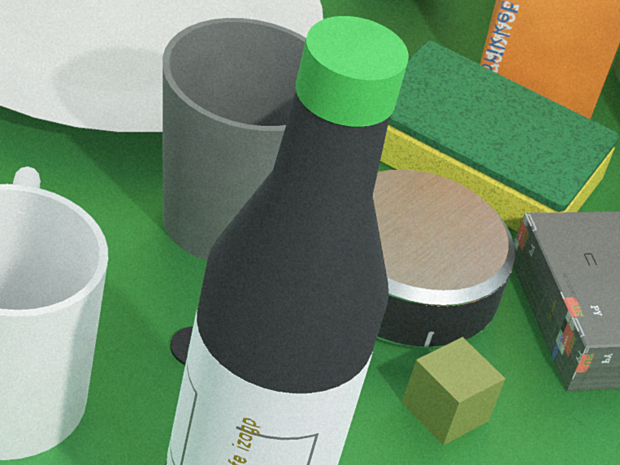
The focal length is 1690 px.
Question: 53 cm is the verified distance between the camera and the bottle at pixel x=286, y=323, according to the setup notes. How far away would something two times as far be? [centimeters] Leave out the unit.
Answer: 106

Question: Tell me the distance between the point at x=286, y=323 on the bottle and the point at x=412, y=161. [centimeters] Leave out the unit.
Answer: 30.1

